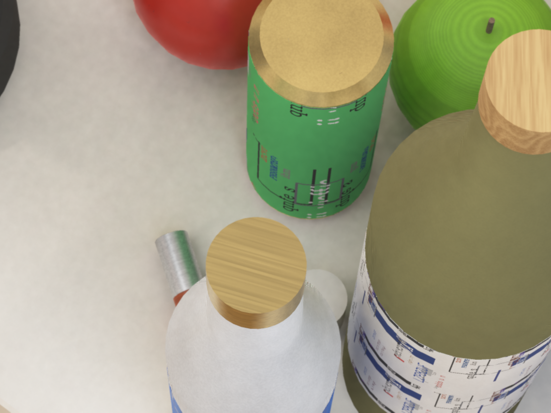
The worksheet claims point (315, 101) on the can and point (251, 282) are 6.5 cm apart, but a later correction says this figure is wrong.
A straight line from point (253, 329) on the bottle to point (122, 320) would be 22.6 cm long.
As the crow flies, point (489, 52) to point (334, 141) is 8.4 cm.
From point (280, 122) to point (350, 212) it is 10.9 cm.
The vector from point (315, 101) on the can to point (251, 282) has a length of 14.2 cm.
